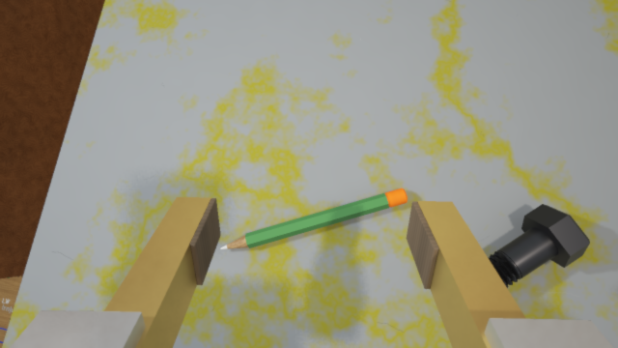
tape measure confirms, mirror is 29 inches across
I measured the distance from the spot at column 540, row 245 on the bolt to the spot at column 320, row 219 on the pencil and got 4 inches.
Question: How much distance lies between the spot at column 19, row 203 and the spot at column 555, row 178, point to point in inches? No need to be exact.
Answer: The direct distance between the spot at column 19, row 203 and the spot at column 555, row 178 works out to 23 inches.

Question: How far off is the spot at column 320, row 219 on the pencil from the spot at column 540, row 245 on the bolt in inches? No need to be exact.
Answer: Going straight from the spot at column 540, row 245 on the bolt to the spot at column 320, row 219 on the pencil covers 4 inches.

